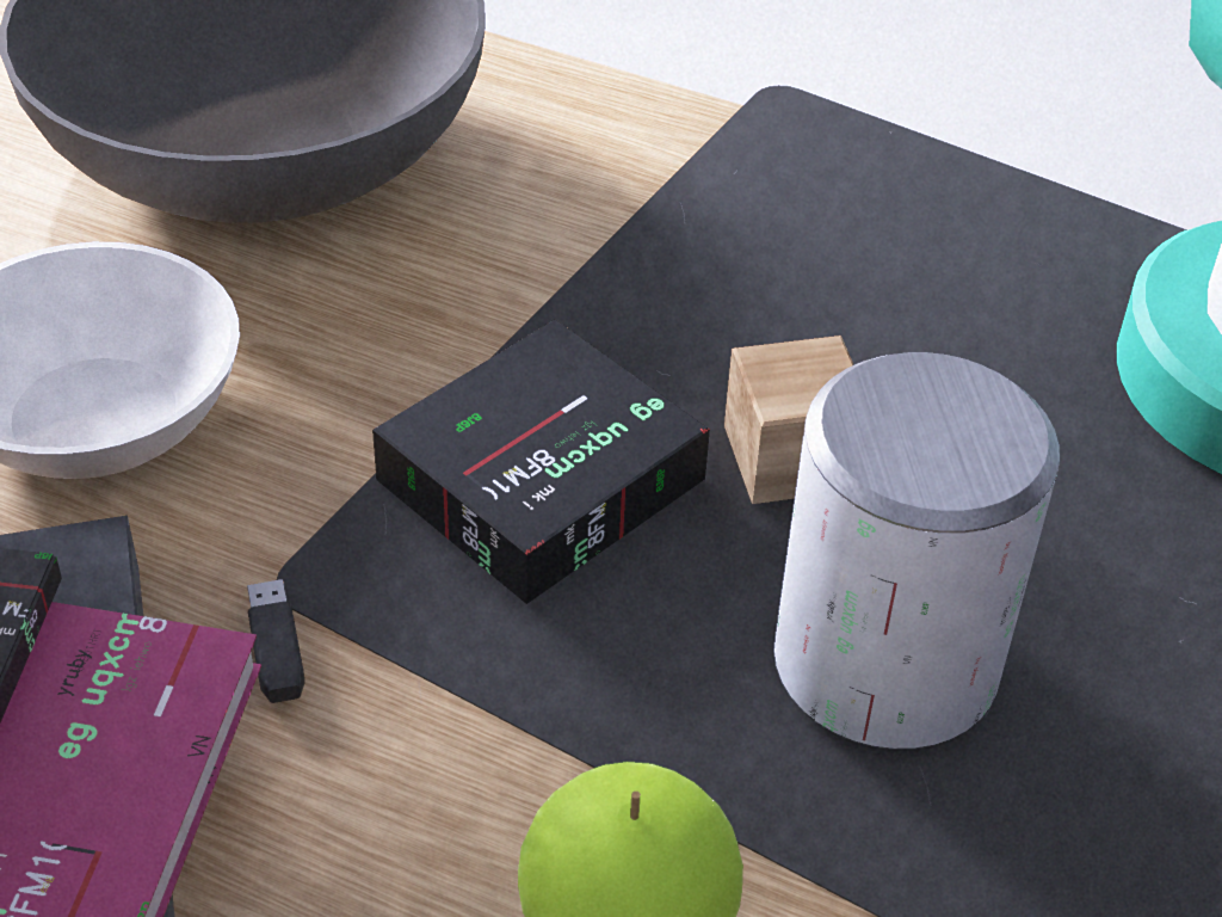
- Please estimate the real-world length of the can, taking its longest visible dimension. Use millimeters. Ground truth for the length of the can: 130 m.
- Roughly 126 mm. The 130 m figure must have the wrong number or unit.
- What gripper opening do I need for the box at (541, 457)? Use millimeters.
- 92 mm.
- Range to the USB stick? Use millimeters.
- 630 mm.
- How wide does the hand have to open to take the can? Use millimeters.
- 72 mm.
